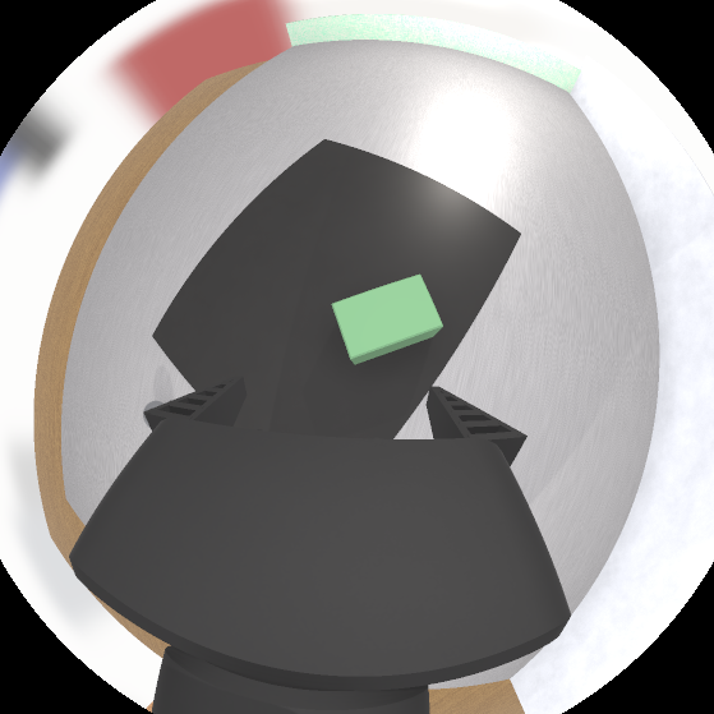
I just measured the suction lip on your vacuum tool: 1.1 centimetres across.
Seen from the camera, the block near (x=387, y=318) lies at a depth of 21.9 centimetres.
